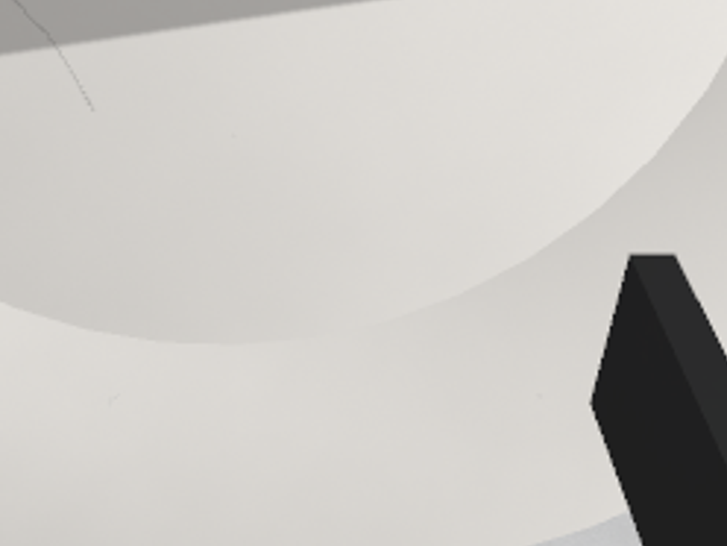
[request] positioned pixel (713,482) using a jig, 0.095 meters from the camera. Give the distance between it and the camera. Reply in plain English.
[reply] Depth: 0.095 meters.
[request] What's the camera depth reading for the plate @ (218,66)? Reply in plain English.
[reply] That's 0.199 meters.
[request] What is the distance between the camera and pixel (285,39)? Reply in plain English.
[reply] That's 0.197 meters.
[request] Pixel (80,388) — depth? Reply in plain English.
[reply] Depth: 0.238 meters.
